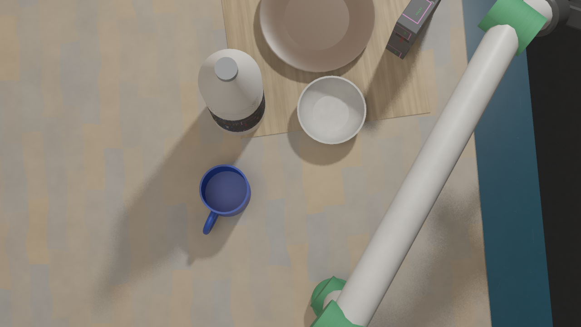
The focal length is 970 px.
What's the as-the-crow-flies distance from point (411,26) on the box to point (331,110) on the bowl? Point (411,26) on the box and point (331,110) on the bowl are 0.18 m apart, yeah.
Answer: That's given as 0.18 m.
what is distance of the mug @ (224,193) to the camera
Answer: 1.263 m.
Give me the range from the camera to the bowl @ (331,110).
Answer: 1.274 m from the camera.
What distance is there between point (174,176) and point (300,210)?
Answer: I get 0.17 m.
